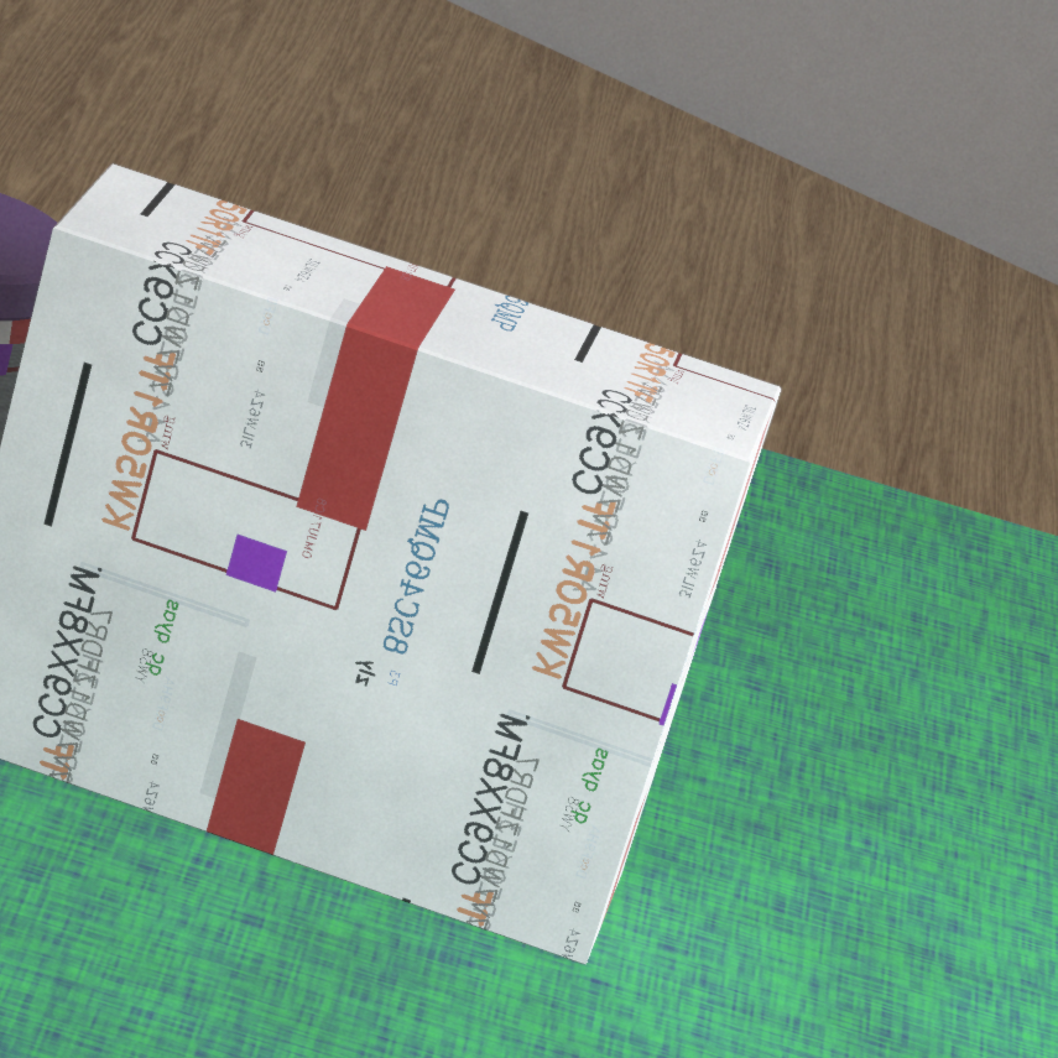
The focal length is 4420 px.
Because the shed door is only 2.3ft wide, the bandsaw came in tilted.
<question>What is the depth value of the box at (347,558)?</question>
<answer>4ft, roughly.</answer>
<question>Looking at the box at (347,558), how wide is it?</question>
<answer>About 0.7ft.</answer>
